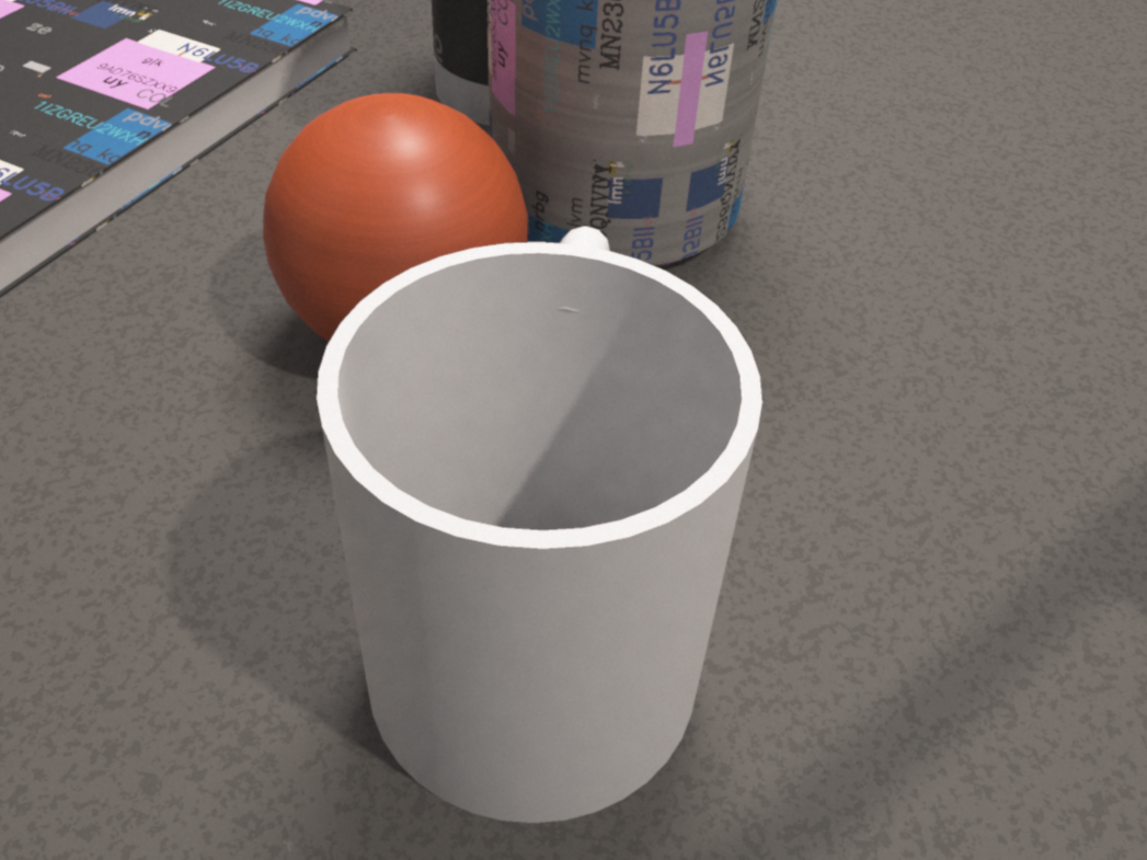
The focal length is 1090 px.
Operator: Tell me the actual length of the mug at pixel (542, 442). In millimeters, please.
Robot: about 106 mm
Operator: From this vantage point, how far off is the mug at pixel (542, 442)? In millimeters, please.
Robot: about 227 mm
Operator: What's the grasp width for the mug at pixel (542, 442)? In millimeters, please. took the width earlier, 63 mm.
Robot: 63 mm
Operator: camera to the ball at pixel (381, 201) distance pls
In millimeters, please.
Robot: about 247 mm
